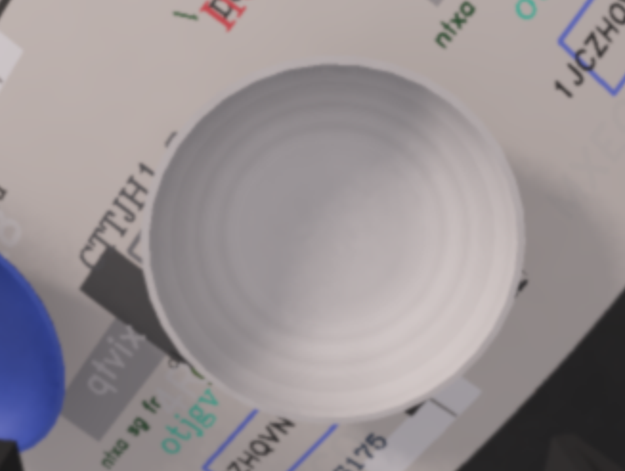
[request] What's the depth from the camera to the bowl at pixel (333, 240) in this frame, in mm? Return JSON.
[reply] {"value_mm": 239}
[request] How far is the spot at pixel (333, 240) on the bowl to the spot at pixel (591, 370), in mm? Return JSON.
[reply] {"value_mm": 1081}
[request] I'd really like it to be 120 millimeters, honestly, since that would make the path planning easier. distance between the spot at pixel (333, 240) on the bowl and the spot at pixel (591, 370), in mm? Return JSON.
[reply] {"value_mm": 1081}
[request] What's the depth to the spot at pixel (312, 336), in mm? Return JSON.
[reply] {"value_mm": 247}
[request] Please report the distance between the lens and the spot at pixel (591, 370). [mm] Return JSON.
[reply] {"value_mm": 1129}
